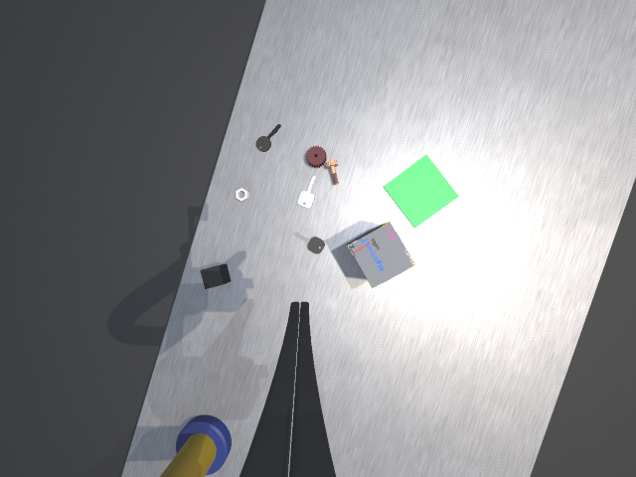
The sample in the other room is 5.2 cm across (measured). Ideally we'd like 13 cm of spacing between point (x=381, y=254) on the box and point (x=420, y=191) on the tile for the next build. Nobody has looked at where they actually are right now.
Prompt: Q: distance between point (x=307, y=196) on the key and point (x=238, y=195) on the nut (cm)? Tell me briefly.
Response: Roughly 11.6 cm in a straight line.

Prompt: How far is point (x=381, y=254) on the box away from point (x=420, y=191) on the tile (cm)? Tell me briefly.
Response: ~14.3 cm

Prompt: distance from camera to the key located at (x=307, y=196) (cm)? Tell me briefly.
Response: Approximately 43.5 cm.

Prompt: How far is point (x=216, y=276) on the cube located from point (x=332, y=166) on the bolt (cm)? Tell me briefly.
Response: I'd say 25.6 cm.

